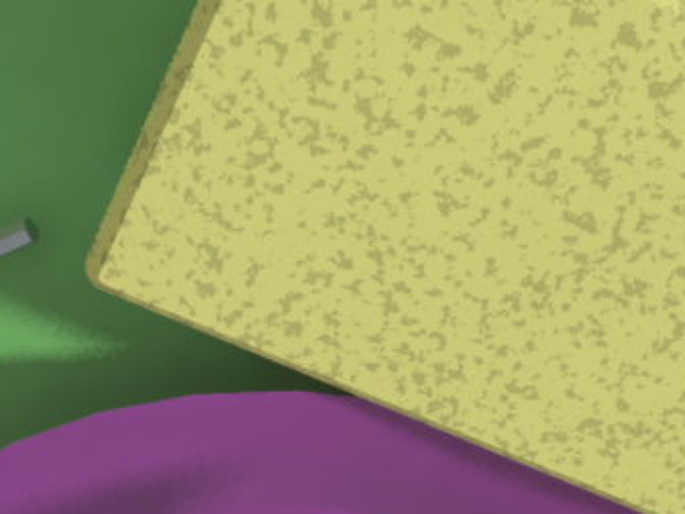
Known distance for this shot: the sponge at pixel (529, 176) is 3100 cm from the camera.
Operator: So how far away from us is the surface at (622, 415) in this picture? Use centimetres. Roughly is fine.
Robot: Around 13 cm.
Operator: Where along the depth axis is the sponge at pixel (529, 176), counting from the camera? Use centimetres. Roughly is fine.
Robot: I think there's been a mix-up: it looks like 12 cm, not 3100 cm.
